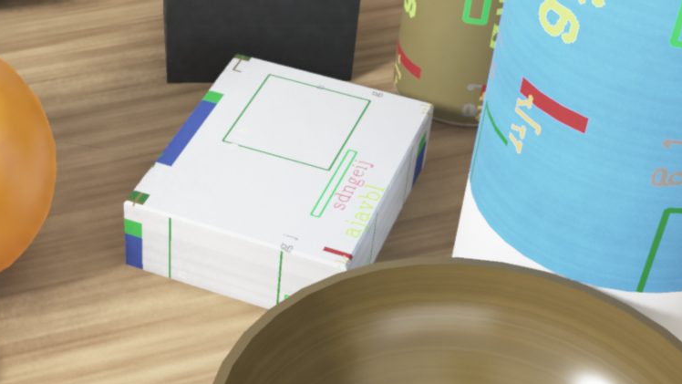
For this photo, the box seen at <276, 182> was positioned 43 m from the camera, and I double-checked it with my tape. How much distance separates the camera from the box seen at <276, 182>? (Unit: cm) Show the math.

43 m can't be right, so I'll go by the picture.
Real size: about 7.9 cm
Edge pixels: (165, 148), (394, 220)
Size in the image = sqrt((394 - 165)^2 + (220 - 148)^2) = 240 px
Focal length: about 1320 px
Depth = focal length * real size / size in the image = 1320 * 7.9 / 240 = 43.5 cm
